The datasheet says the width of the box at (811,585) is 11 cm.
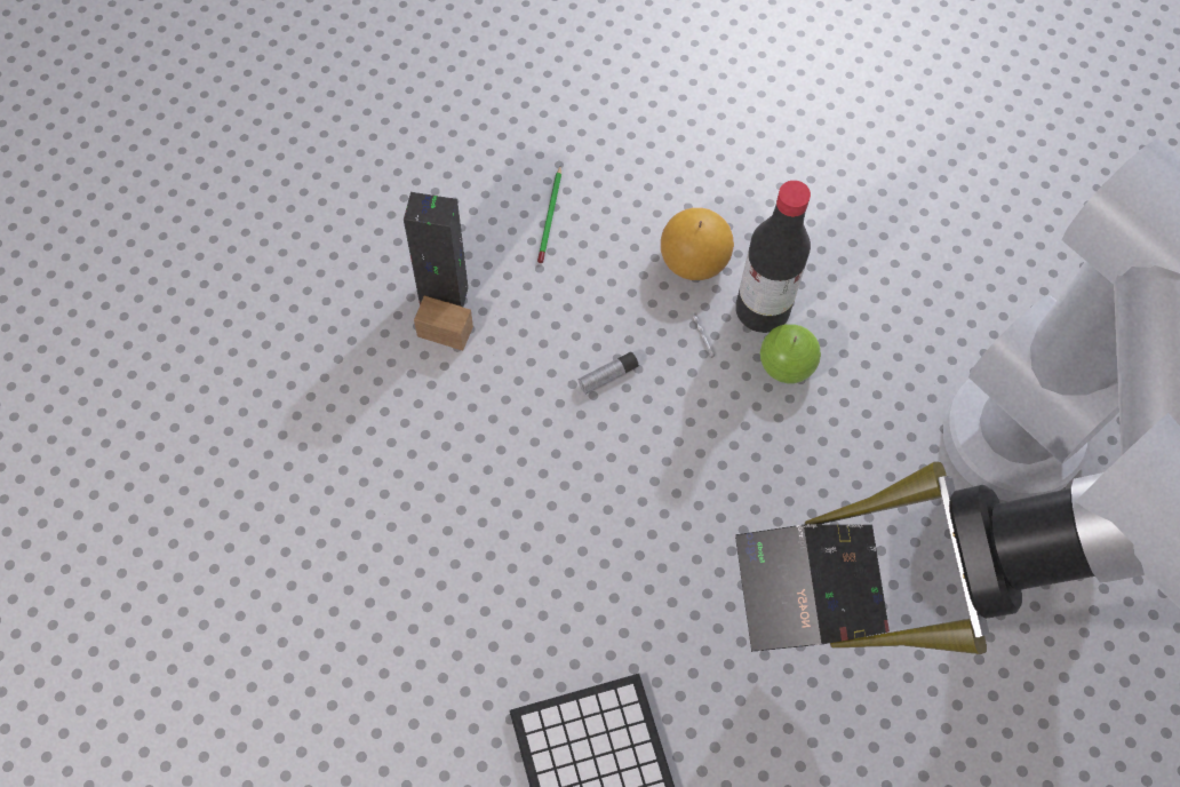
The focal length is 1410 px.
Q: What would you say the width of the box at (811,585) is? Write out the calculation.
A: Real size = 11.0 cm (from the question)
Answer: 11.0 cm
